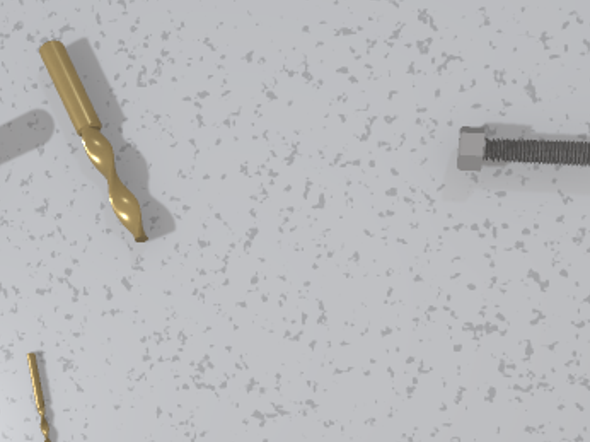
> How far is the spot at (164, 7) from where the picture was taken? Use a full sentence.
The camera is separated from the spot at (164, 7) by 32.7 cm.
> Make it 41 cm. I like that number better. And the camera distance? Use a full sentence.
The range from the camera to the spot at (164, 7) is 32.7 cm.
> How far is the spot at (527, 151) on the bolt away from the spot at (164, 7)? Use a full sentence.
The Euclidean distance from the spot at (527, 151) on the bolt to the spot at (164, 7) measures 17.6 cm.
